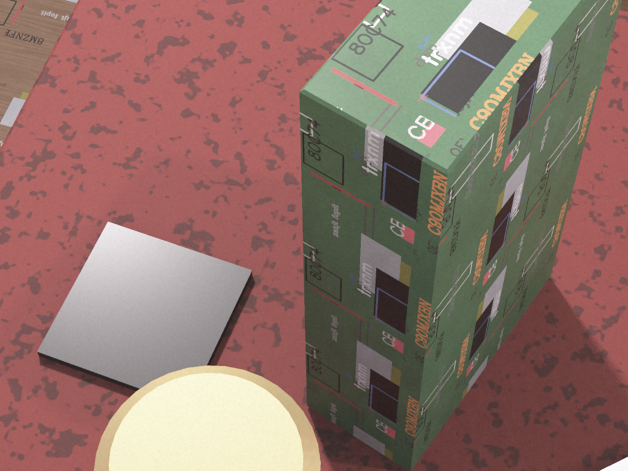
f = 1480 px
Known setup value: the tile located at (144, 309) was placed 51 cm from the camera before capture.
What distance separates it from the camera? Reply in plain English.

51 cm, as you mentioned.

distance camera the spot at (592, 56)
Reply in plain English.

39.9 cm from the camera.

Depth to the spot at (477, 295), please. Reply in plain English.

It's 42.9 cm away.

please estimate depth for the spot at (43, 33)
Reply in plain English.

It's 165.2 cm away.

